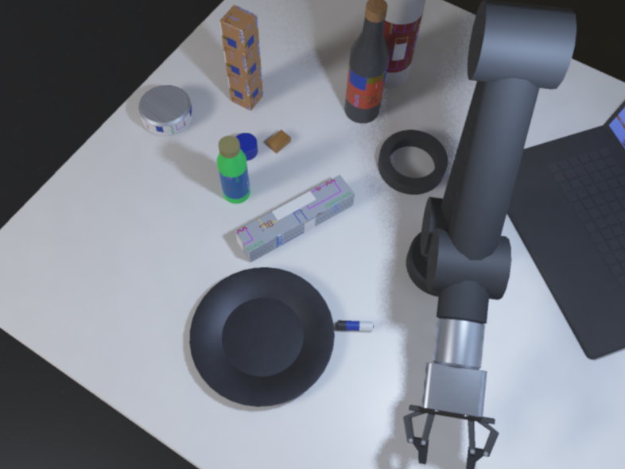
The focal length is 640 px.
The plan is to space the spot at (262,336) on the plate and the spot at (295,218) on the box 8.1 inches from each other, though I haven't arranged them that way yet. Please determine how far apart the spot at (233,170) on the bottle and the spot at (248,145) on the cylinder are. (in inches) About 4.6 inches
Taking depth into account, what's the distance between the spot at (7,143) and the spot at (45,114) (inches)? About 6.4 inches
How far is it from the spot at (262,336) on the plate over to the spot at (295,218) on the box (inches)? About 7.1 inches
